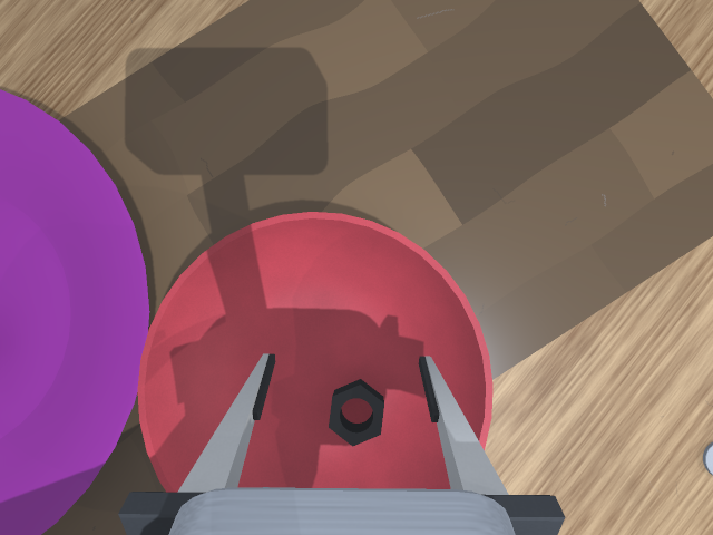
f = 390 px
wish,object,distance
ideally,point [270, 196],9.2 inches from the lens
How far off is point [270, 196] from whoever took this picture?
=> That's 8.5 inches.
